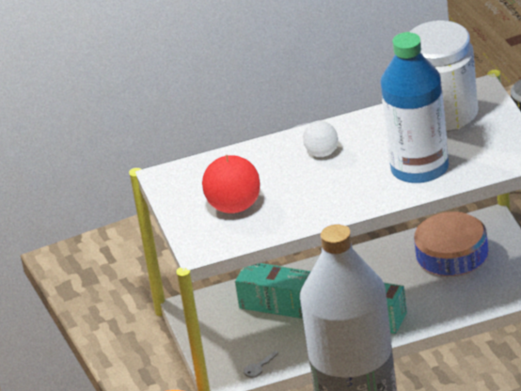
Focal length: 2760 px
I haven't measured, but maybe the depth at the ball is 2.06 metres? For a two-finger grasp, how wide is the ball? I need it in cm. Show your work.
Depth ~ 305.4 cm
Edges: (303, 139), (338, 139)
Span in the image = 338 - 303 = 35 px
True span = depth * span in the image / focal length = 305.4 * 35 / 2760 = 3.9 cm
